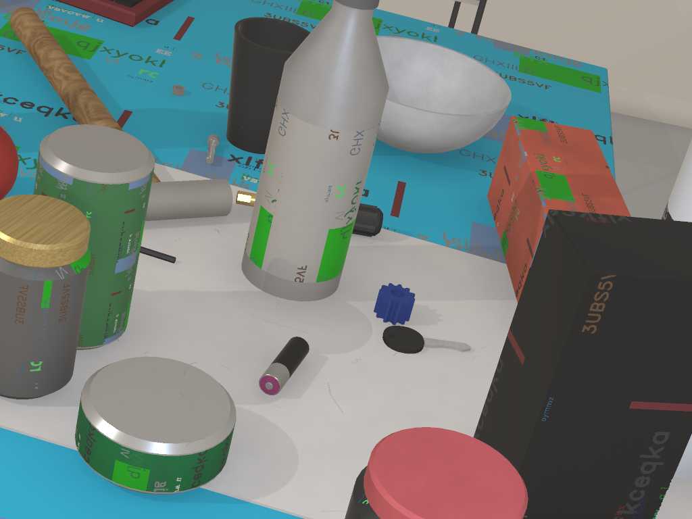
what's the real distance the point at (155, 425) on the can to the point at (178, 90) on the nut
~0.494 m
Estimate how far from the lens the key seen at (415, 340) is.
~0.954 m
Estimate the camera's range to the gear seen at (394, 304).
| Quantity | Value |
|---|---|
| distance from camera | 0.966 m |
0.966 m
